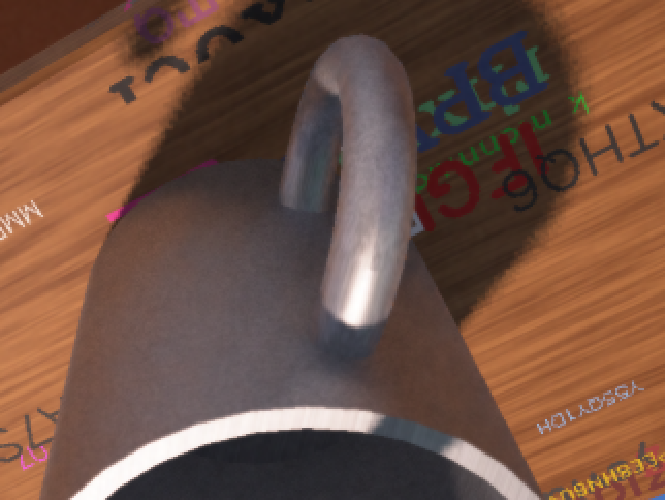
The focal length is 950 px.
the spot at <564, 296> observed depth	22.3 centimetres
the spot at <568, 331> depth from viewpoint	22.7 centimetres
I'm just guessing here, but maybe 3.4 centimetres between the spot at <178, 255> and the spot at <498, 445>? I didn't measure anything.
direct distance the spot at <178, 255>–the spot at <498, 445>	6.4 centimetres
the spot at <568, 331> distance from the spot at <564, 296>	0.9 centimetres
